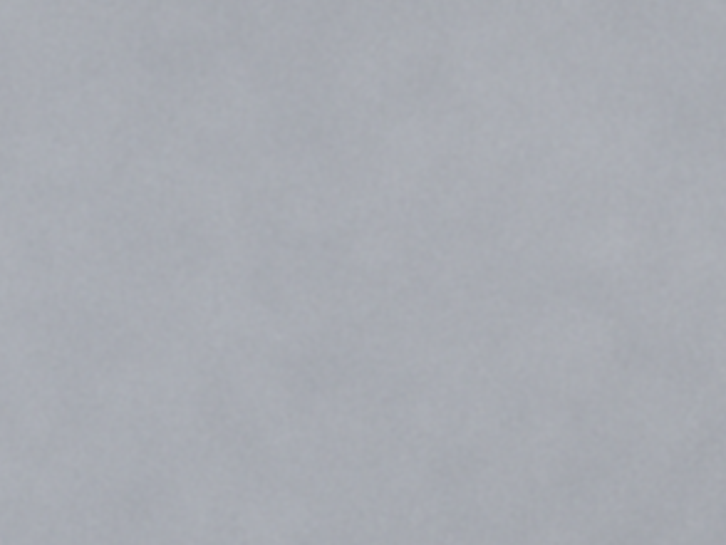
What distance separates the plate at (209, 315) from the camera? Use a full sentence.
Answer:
In camera coordinates, the plate at (209, 315) has a depth of 131 mm.
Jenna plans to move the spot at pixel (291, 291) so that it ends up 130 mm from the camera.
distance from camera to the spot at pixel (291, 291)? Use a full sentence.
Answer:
The scene depth at the spot at pixel (291, 291) is 132 mm.
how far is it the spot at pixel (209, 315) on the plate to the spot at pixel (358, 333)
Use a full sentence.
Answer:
Taking depth into account, the spot at pixel (209, 315) on the plate and the spot at pixel (358, 333) are 16 mm apart.
